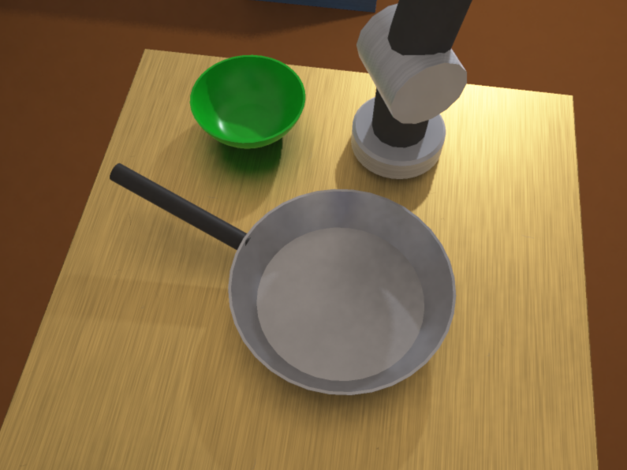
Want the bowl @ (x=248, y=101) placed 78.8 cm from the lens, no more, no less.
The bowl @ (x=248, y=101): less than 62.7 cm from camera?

no

